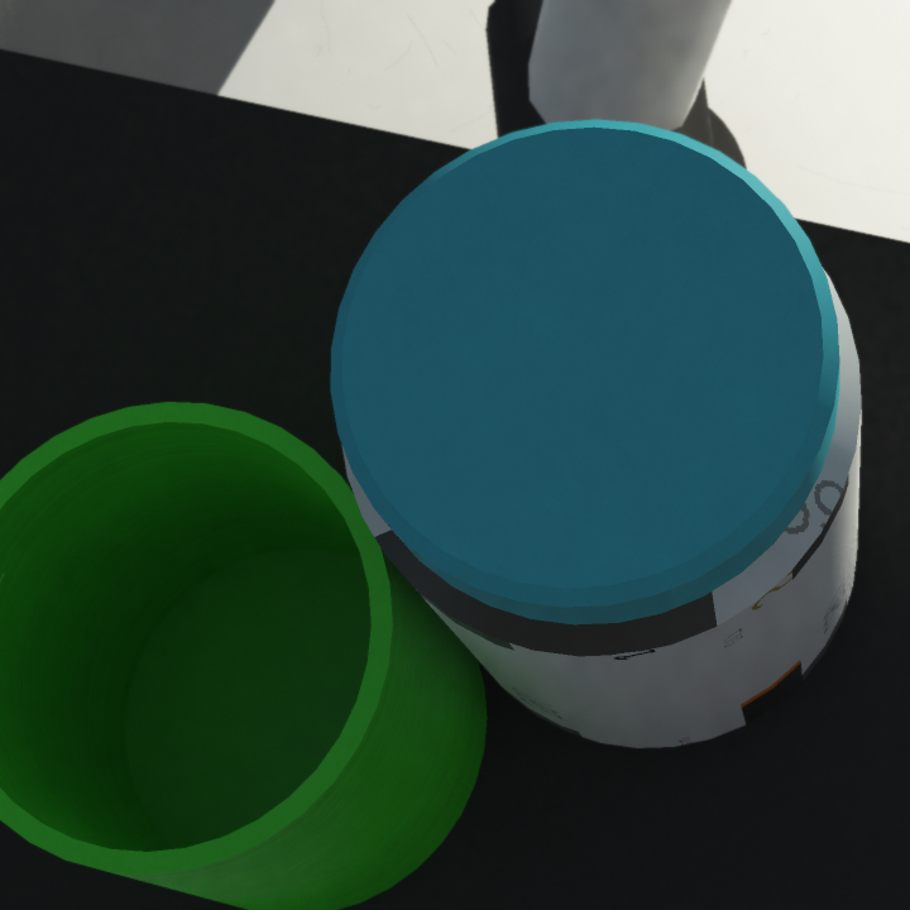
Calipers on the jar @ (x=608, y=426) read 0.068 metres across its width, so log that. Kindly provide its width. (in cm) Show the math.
True size ≈ 6.8 cm (as stated)
There's nothing to calculate: the width is 6.8 cm.
